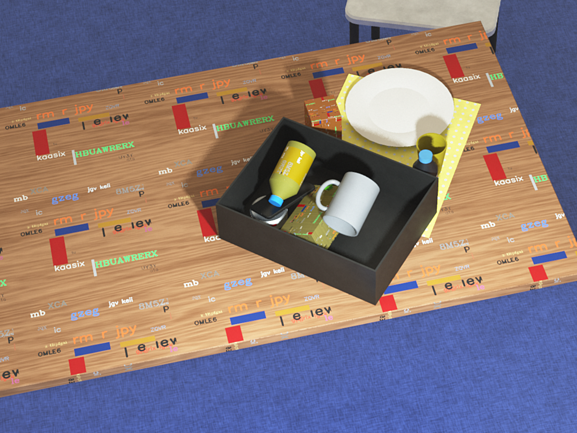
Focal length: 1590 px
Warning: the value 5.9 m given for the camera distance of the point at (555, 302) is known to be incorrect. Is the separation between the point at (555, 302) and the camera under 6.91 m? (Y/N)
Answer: Y
